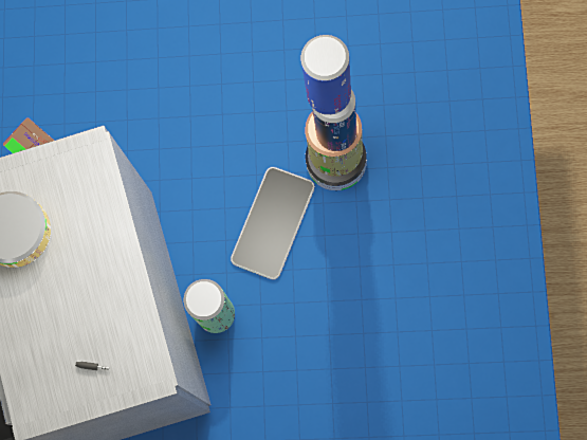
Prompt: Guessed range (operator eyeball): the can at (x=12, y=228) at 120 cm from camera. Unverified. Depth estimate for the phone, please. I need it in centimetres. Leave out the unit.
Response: 174

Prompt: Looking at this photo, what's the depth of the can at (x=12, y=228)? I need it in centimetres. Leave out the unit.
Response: 143

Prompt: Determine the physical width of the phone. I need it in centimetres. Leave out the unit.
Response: 7

